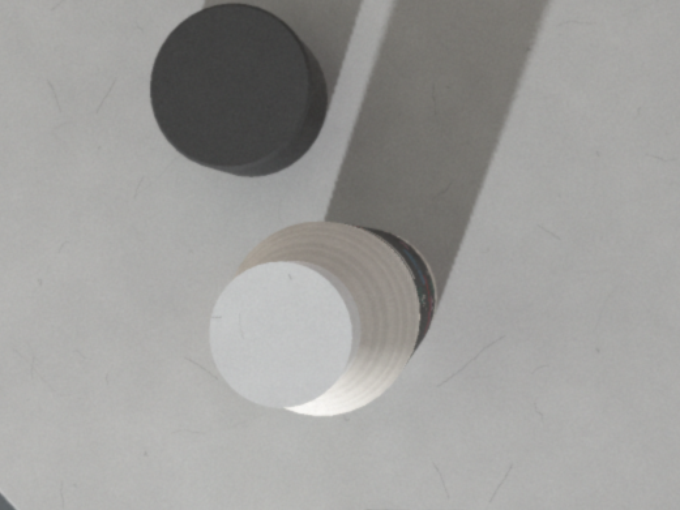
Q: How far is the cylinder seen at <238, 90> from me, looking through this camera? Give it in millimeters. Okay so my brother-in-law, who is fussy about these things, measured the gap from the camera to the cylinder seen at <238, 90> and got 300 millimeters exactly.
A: 300 millimeters
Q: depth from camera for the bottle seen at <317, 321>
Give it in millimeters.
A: approximately 182 millimeters
